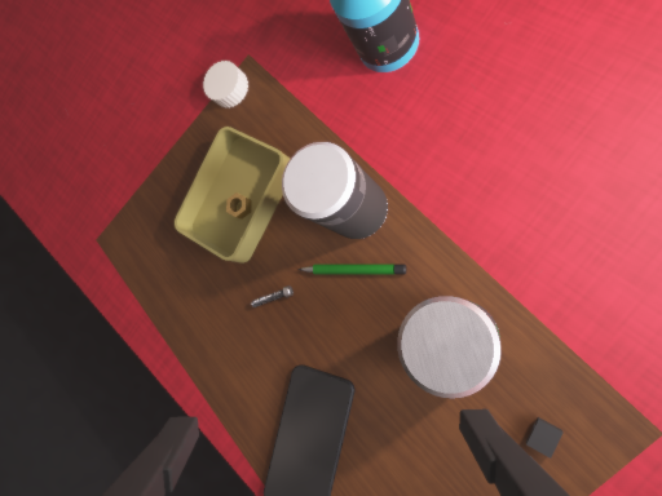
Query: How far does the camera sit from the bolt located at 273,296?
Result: 490 mm
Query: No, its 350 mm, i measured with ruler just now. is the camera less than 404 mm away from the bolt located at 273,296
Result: yes
